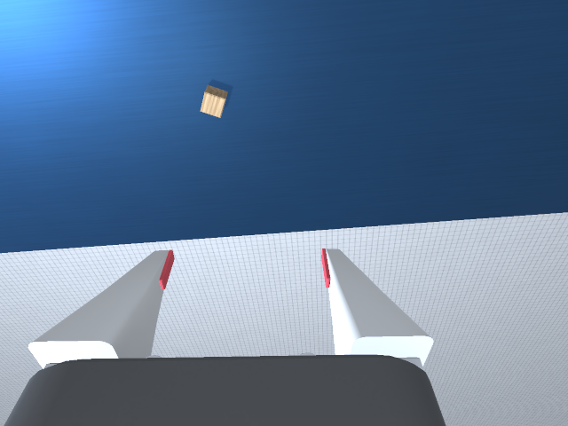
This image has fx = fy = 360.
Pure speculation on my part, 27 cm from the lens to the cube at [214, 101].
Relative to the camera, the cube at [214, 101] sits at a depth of 29 cm.
